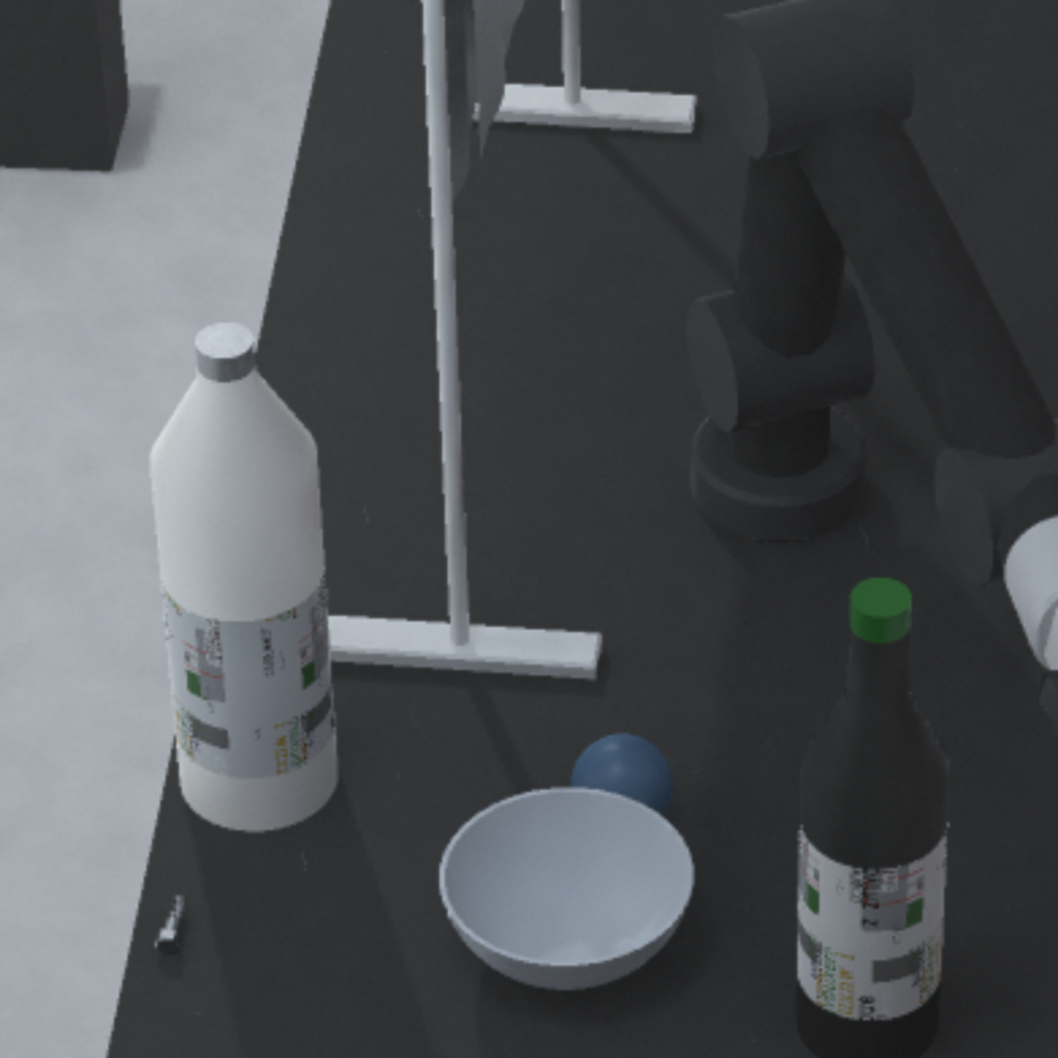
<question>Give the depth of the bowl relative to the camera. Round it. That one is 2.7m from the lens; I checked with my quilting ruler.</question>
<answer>From what you told me, 2.7m.</answer>
